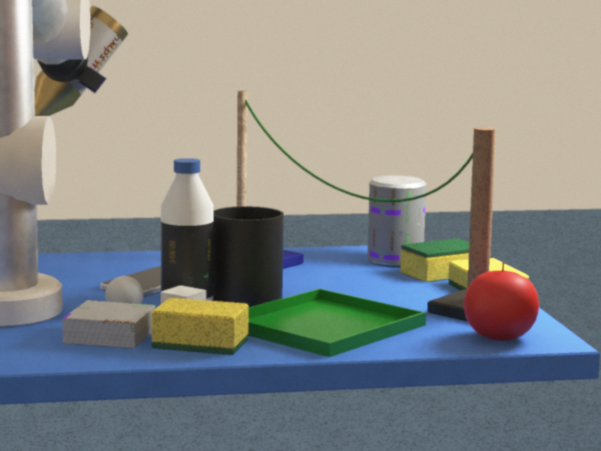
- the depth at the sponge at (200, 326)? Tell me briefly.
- That's 1.47 meters.
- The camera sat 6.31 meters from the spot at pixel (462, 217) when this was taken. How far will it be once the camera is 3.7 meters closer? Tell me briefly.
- Going by the figure you gave, it's 2.61 meters.
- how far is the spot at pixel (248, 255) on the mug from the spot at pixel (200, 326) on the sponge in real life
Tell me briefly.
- I get 0.18 meters.
